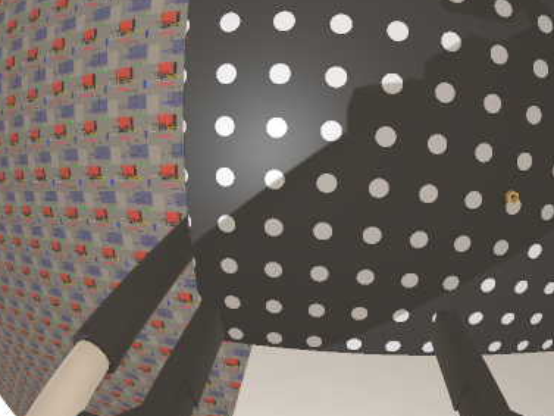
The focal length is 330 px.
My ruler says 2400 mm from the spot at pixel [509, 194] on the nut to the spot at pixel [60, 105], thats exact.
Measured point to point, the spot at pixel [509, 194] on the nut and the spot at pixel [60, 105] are 2400 mm apart.
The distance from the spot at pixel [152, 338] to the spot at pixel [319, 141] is 2510 mm.
